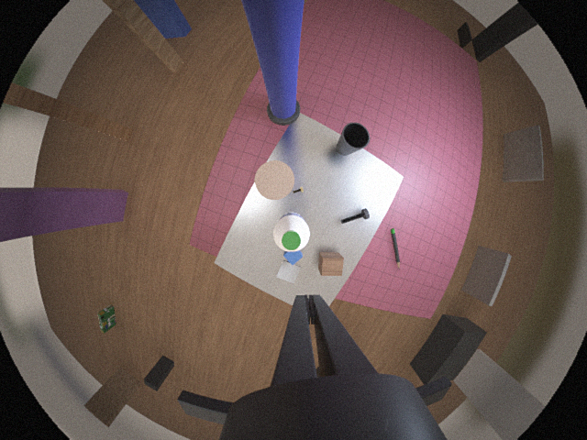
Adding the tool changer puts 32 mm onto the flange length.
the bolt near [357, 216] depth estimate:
488 mm
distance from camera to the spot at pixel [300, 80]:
470 mm
